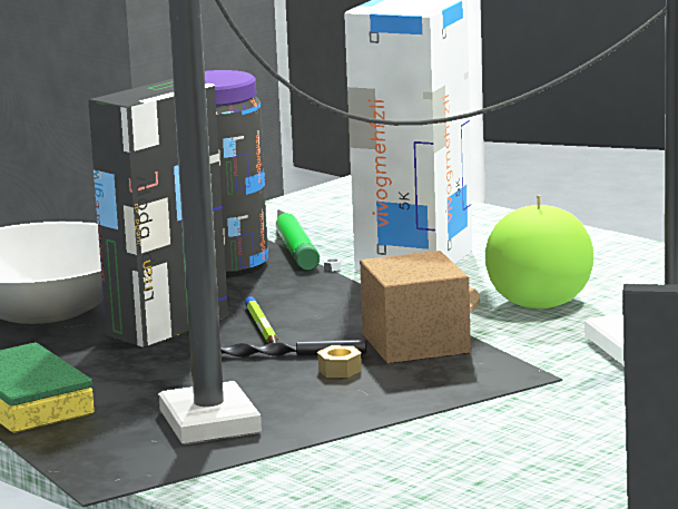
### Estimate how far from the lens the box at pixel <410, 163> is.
1.6 metres.

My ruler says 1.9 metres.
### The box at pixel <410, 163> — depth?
1.9 metres.

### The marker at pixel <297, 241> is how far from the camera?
2 metres.

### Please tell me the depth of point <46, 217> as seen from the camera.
3.7 metres.

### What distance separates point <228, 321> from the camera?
1.8 metres.

